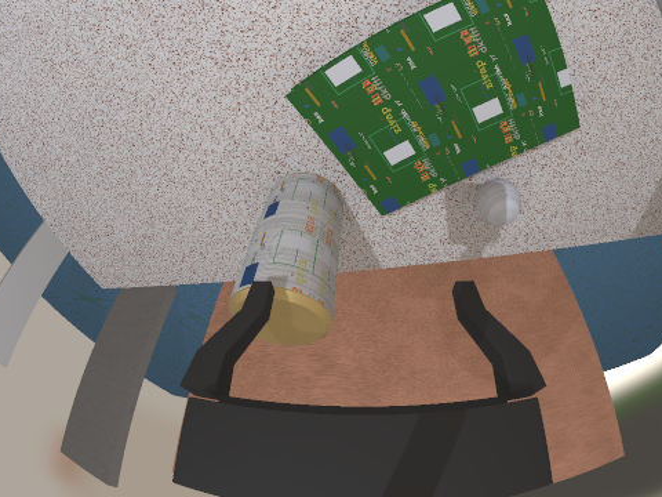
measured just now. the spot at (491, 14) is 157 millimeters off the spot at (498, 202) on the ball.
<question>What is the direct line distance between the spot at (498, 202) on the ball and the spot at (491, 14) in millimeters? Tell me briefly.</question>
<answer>I get 157 millimeters.</answer>
